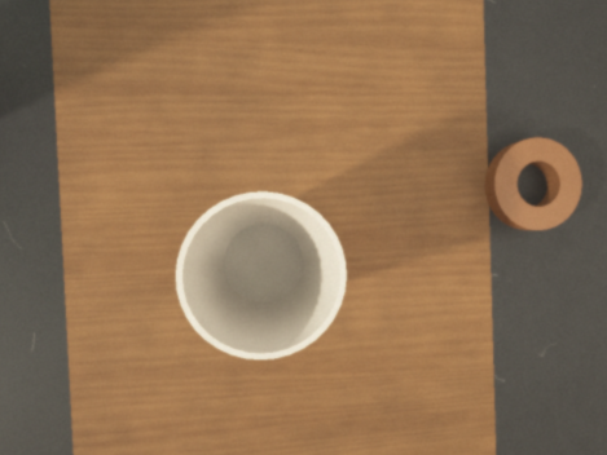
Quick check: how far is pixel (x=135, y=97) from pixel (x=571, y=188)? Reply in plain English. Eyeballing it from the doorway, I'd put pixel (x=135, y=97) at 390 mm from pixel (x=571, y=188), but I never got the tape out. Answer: About 302 mm, straight-line.
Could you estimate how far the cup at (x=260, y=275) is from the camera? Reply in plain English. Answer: I'd estimate 401 mm.
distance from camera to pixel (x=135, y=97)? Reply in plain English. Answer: Pixel (x=135, y=97) sits about 400 mm away.
